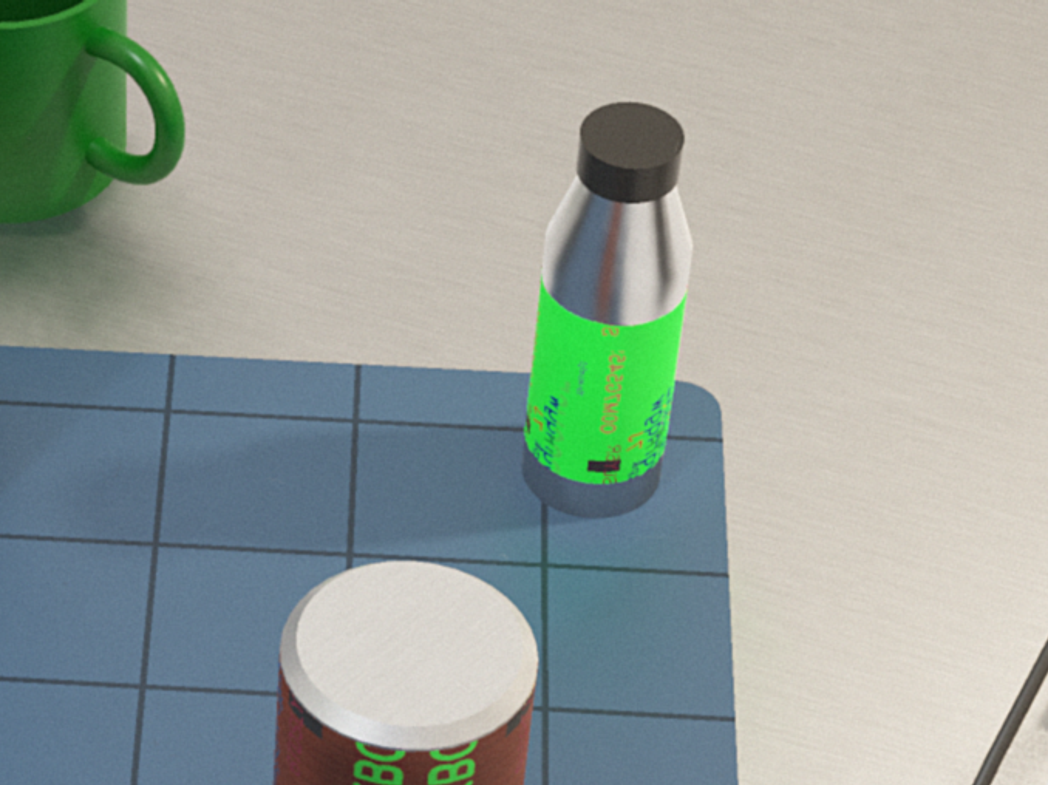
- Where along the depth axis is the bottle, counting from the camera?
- 118.8 cm.
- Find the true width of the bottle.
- 4.2 cm.
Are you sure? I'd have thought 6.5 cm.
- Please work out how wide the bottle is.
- 4.2 cm.
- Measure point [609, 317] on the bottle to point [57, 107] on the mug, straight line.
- 21.9 cm.
